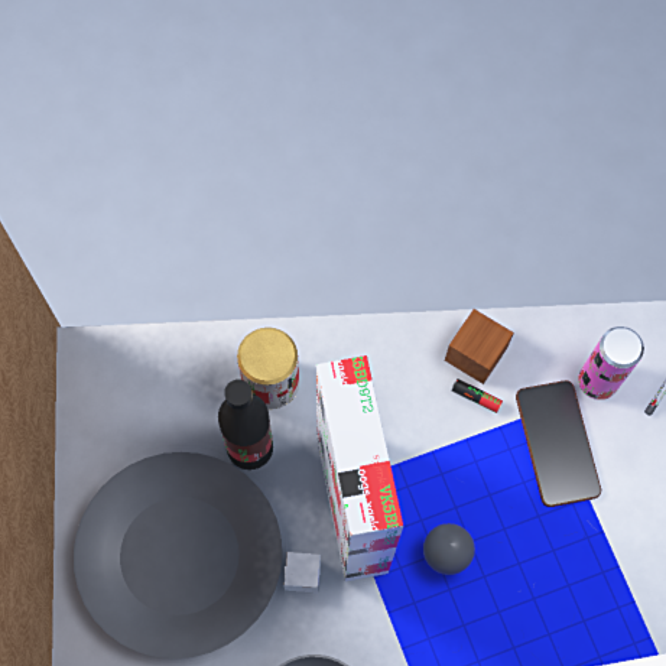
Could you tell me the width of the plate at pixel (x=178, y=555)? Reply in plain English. The width across the plate at pixel (x=178, y=555) works out to 0.25 metres.
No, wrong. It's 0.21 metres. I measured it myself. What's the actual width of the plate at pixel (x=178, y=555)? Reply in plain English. The width of the plate at pixel (x=178, y=555) is 0.21 metres.
